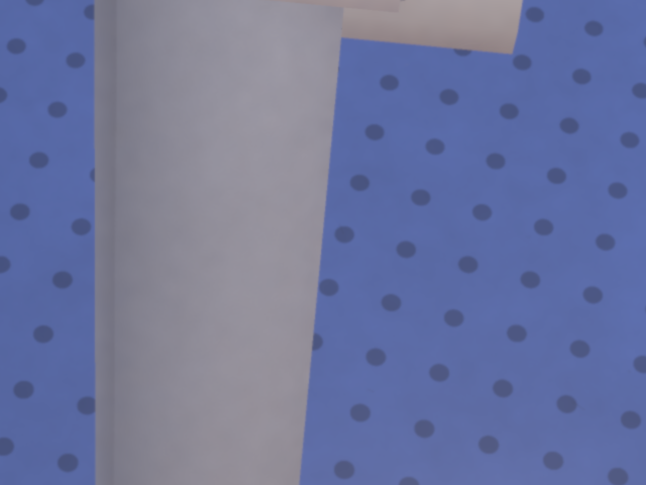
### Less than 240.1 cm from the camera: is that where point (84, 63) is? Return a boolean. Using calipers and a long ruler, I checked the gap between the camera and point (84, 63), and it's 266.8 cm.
False.

